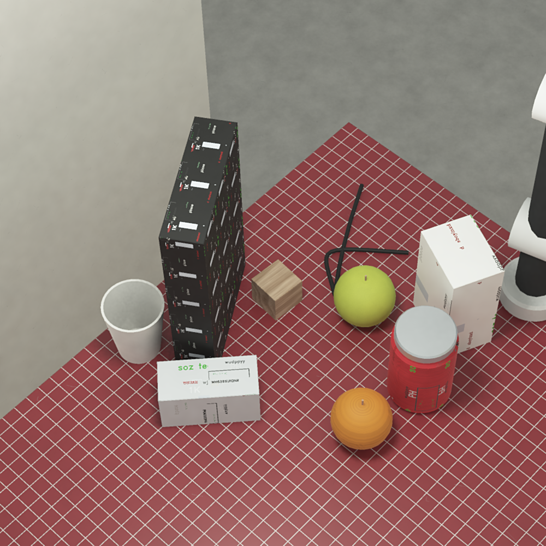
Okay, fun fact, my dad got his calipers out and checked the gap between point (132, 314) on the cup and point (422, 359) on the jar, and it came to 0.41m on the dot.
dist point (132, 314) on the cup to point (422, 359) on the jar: 0.41m
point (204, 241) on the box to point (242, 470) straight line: 0.34m
